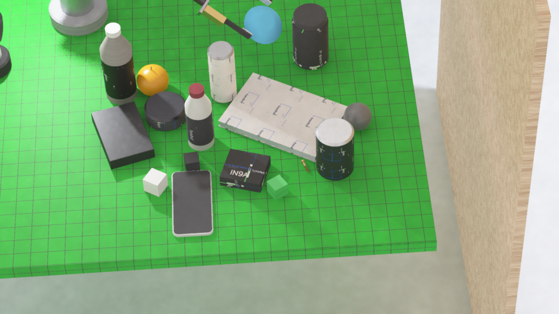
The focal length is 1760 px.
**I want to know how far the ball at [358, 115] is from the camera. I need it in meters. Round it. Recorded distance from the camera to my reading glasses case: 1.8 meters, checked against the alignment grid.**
3.5 meters.

